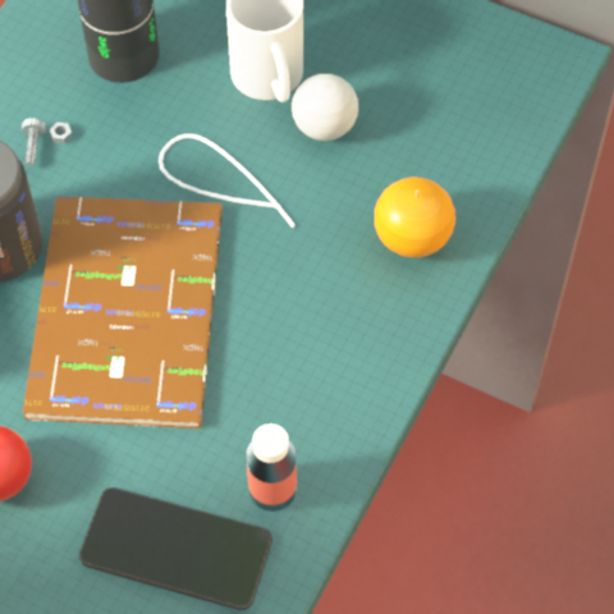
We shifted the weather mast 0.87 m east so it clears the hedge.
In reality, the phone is 0.08 m wide.
